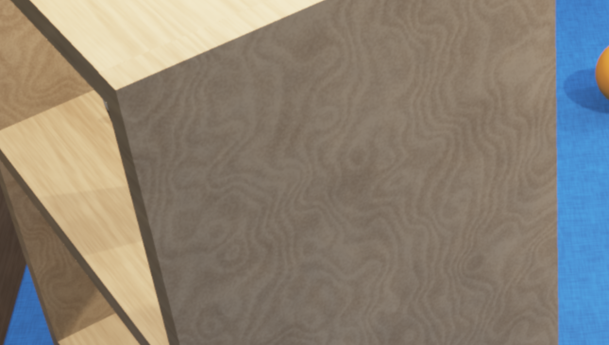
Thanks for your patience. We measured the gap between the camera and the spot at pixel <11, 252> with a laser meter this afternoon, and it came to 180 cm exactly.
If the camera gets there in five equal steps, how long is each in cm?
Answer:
36 cm
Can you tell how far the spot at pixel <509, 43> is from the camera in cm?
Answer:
Approx. 69.8 cm
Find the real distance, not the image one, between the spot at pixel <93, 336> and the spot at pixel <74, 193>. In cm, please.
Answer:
Approx. 21.6 cm
